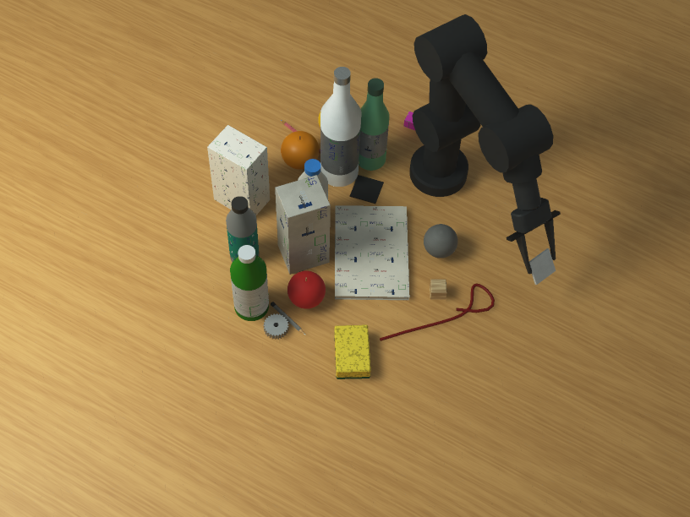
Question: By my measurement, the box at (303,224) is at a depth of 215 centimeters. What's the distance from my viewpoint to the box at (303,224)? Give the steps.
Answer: Distance = 215.0 cm (as stated)
So the depth is 215.0 cm.
